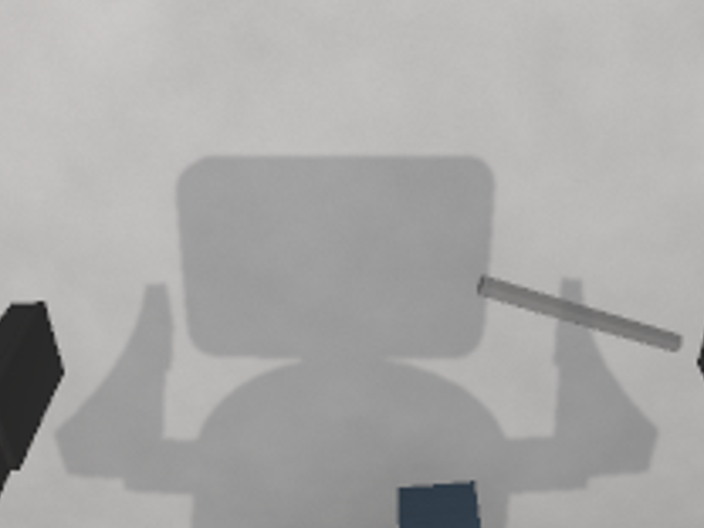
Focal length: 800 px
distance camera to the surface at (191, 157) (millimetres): 221
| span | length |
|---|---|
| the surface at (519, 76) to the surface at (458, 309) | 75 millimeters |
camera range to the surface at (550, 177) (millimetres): 220
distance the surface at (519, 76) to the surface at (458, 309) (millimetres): 75
